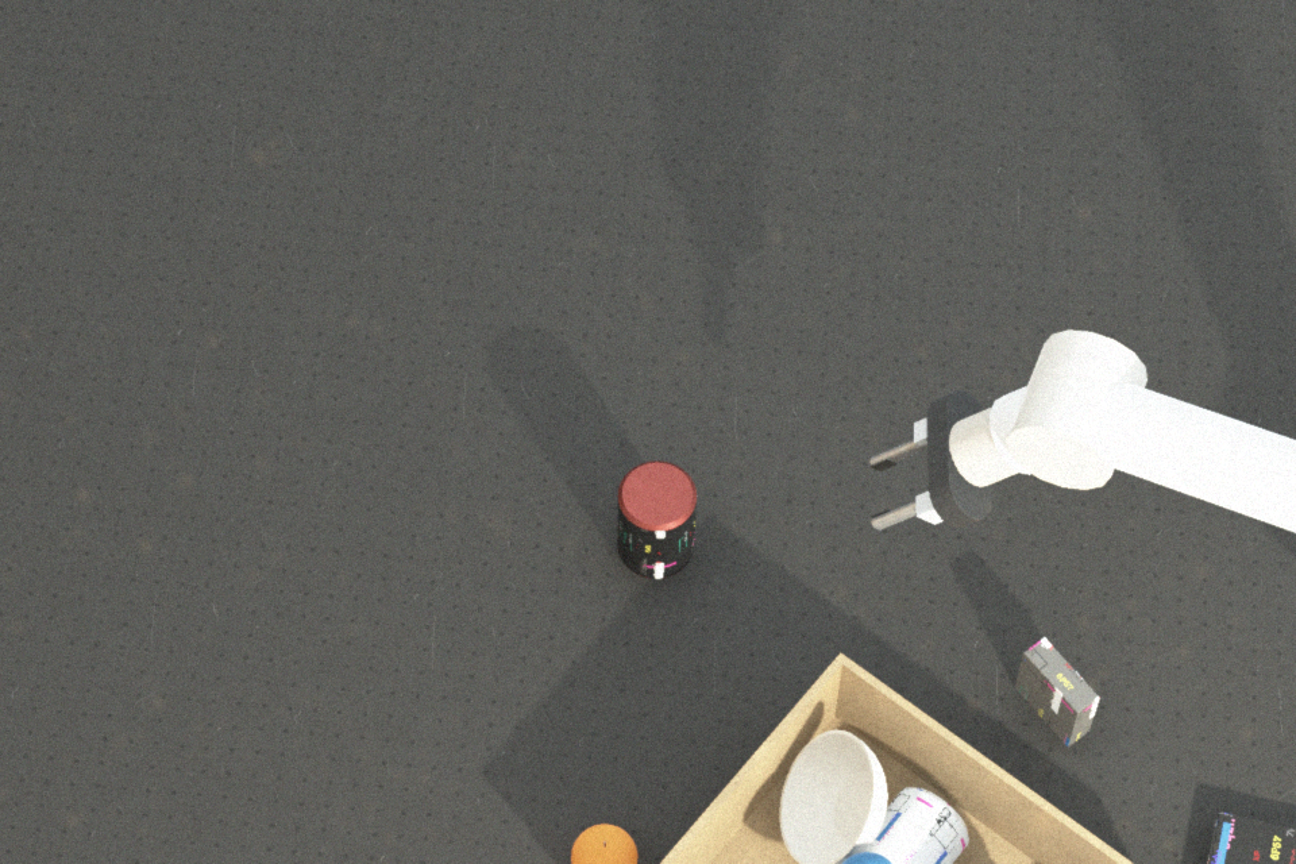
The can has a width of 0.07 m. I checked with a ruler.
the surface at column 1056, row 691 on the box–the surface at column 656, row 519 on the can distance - 0.39 m
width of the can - 0.07 m
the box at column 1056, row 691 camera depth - 3.21 m
